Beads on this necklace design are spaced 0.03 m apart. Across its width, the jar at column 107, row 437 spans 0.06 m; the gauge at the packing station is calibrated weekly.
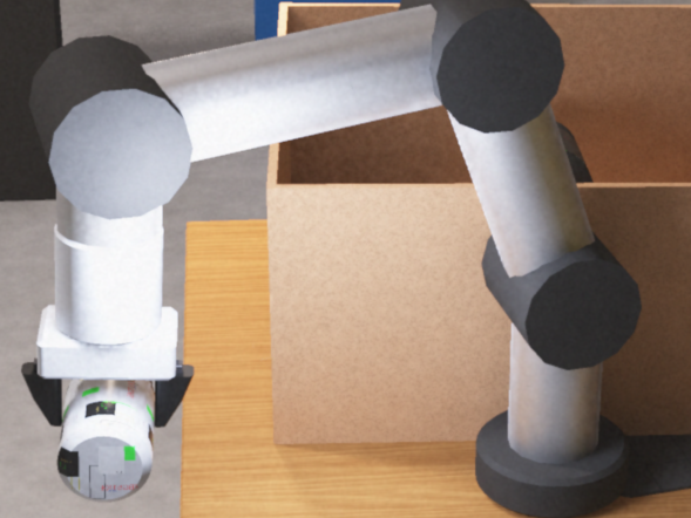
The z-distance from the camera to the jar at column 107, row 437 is 1.31 m.
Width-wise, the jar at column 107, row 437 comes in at 0.06 m.
